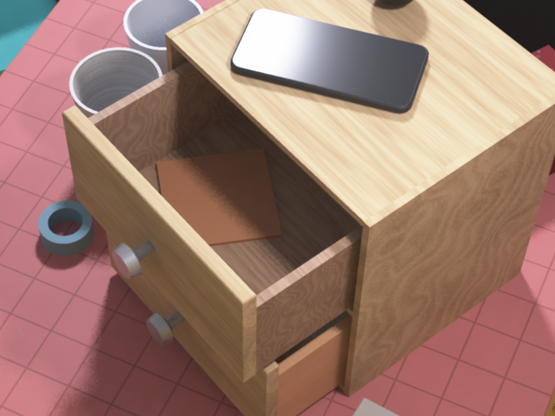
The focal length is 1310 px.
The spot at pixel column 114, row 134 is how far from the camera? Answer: The spot at pixel column 114, row 134 sits 103.1 cm from the camera.
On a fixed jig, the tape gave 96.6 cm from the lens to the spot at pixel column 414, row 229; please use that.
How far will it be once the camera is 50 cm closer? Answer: That would be 46.6 cm.
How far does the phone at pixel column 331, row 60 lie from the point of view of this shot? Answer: The phone at pixel column 331, row 60 has a depth from the camera of 99.7 cm.
